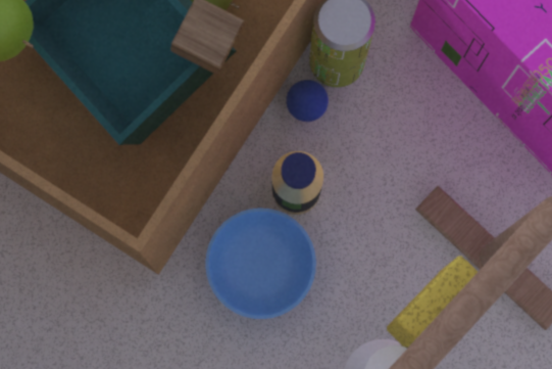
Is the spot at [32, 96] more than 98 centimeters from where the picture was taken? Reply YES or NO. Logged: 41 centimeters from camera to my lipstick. YES
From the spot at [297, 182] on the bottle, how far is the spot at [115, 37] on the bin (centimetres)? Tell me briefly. Just about 24 centimeters.
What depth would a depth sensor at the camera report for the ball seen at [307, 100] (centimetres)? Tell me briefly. About 115 centimeters from the camera.
